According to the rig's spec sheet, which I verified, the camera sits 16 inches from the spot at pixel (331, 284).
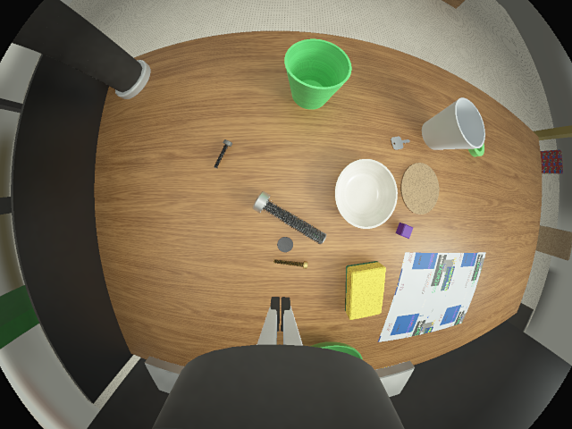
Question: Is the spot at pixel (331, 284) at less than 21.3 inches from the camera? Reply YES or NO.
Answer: YES

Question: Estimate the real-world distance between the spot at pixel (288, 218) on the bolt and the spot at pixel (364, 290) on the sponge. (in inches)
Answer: Straight line: 8.3 inches.

